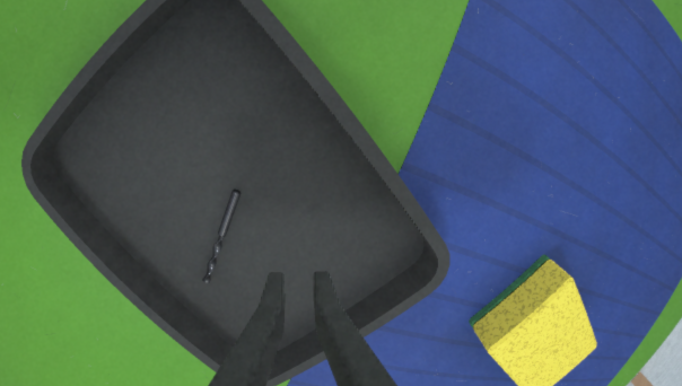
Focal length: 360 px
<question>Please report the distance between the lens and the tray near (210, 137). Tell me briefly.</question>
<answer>That's 15.9cm.</answer>
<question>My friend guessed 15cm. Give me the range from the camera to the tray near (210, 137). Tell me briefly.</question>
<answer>Close to 15.9cm.</answer>
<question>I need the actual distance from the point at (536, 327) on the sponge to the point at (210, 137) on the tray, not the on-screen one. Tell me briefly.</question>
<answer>Around 22.3cm.</answer>
